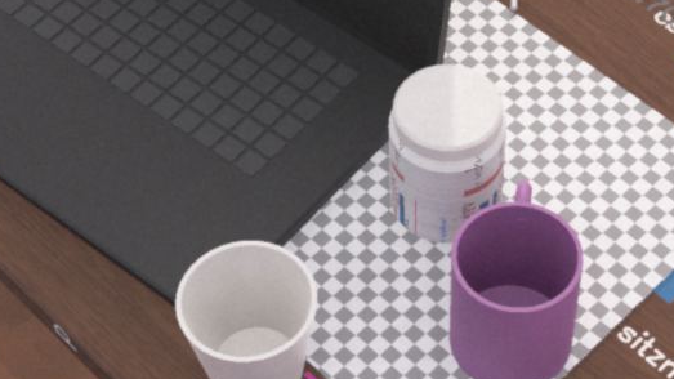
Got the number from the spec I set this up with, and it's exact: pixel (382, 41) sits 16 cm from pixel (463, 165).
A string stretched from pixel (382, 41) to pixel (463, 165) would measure 16 cm.
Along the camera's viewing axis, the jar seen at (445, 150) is 98.2 cm out.
